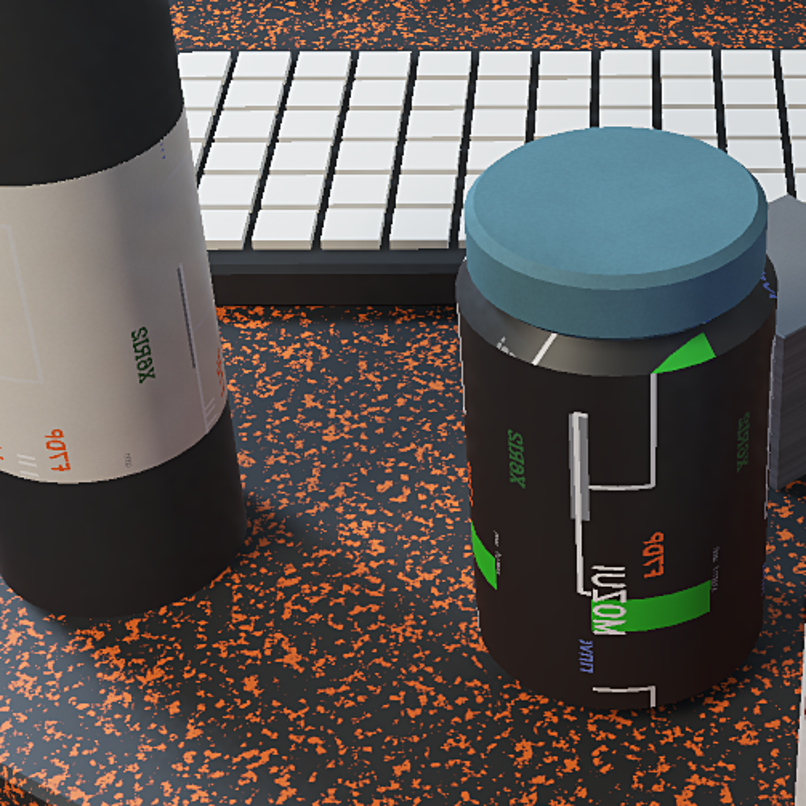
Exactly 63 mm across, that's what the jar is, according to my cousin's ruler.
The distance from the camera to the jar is 420 mm.
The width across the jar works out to 63 mm.
